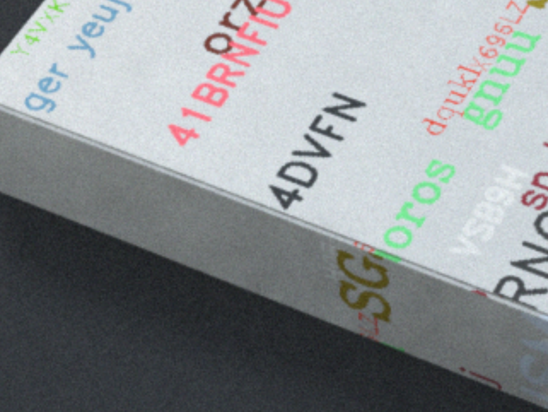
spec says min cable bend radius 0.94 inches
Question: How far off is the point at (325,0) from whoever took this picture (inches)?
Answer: 23.2

